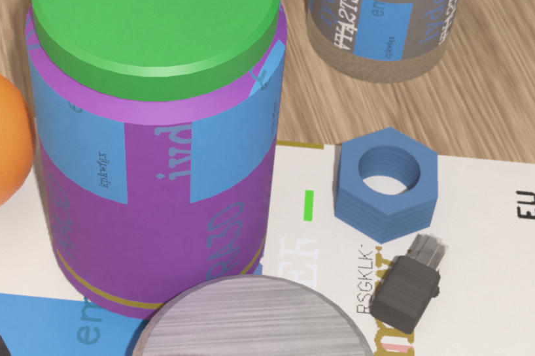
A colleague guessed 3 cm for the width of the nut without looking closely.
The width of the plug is 2 cm.
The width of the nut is 4 cm.
